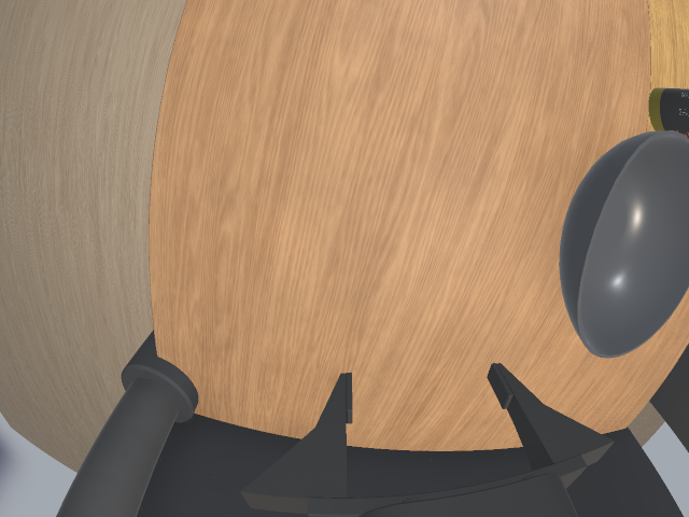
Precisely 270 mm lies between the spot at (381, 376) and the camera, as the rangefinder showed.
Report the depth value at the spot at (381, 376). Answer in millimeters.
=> 270
